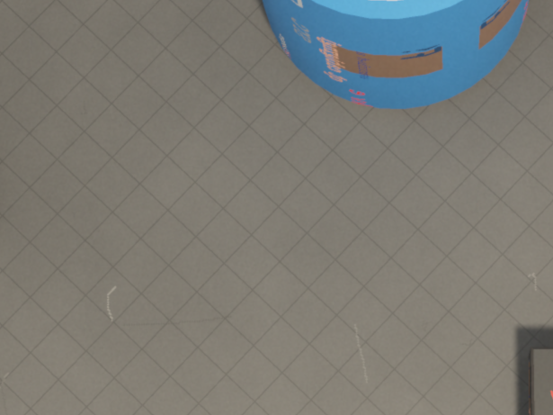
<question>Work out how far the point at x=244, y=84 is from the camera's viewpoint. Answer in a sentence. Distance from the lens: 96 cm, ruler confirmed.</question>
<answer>In camera coordinates, the point at x=244, y=84 has a depth of 96 cm.</answer>
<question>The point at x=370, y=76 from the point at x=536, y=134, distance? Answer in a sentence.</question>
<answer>The Euclidean distance from the point at x=370, y=76 to the point at x=536, y=134 measures 8.3 cm.</answer>
